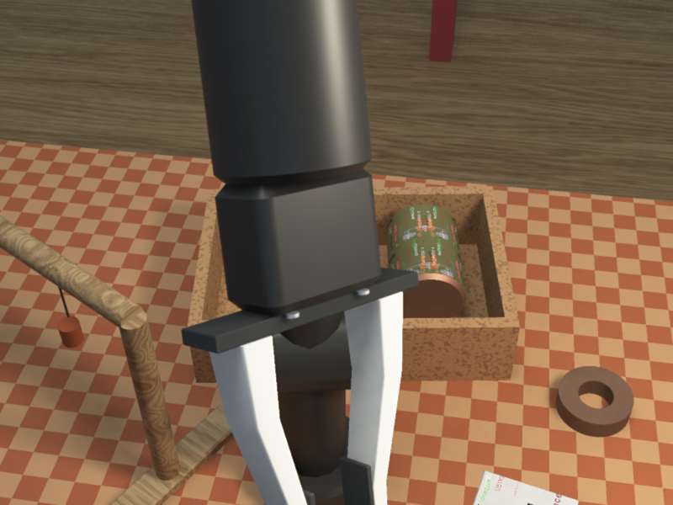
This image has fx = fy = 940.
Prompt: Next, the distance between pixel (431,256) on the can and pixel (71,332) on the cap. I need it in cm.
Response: around 34.9 centimeters

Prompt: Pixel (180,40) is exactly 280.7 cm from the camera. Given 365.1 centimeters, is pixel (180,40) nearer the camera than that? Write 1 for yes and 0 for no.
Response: 1

